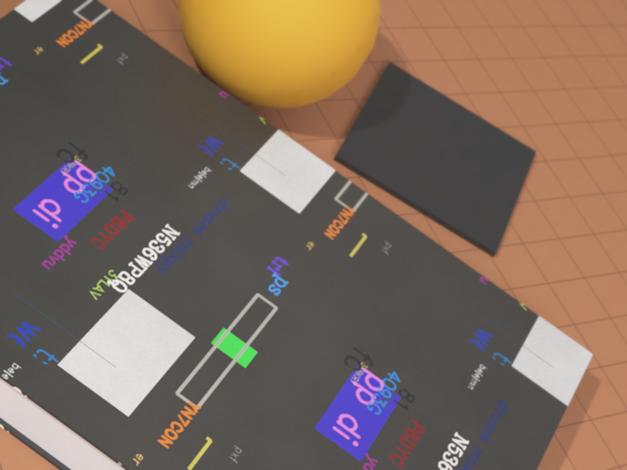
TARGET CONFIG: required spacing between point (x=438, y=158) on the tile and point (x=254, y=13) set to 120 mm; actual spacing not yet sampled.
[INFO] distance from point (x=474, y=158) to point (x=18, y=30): 168 mm
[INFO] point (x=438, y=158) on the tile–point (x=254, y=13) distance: 96 mm
